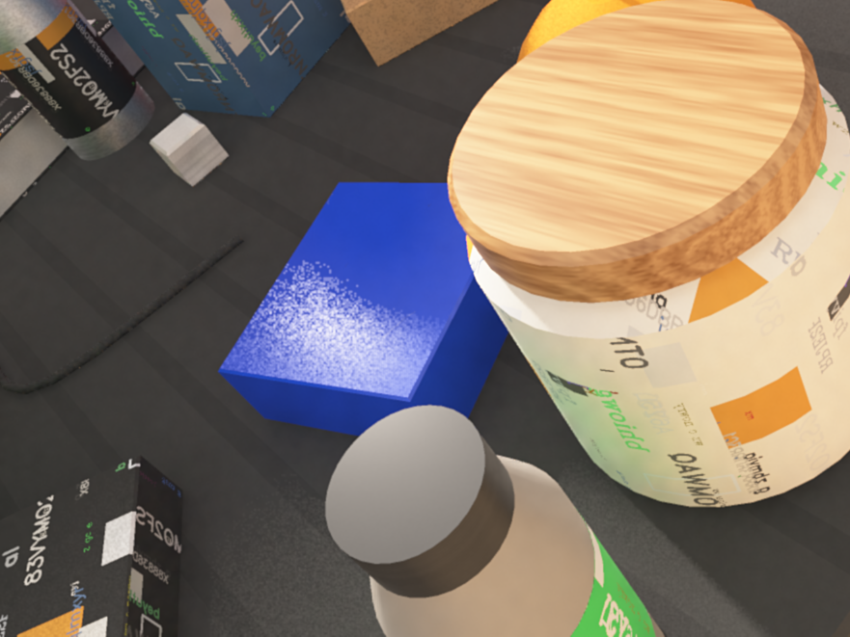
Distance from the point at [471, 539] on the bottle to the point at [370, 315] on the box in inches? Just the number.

5.7

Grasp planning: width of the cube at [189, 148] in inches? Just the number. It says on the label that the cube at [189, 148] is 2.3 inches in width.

2.3

